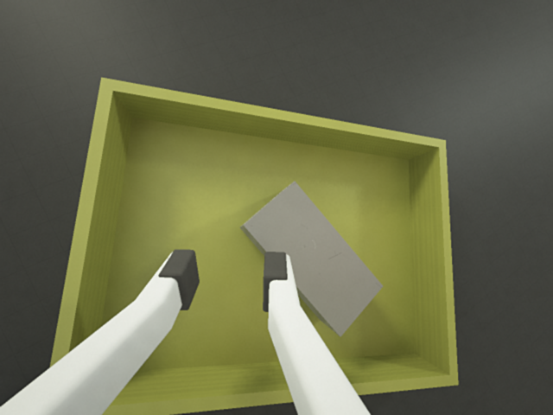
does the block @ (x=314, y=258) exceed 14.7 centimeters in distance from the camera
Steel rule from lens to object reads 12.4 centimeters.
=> No.
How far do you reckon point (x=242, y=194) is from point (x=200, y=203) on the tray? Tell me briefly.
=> Straight line: 2.6 centimeters.
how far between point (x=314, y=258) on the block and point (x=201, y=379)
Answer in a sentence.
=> I get 8.4 centimeters.
